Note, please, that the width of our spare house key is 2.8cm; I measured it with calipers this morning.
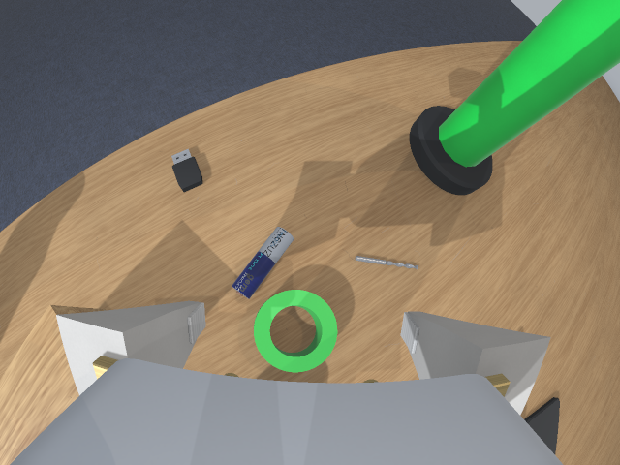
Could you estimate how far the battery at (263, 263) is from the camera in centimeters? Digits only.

18.1

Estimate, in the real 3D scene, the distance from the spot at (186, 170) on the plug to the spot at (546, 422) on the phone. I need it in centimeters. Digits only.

42.7

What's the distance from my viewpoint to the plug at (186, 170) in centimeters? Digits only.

19.4

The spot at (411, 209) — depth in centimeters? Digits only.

22.9

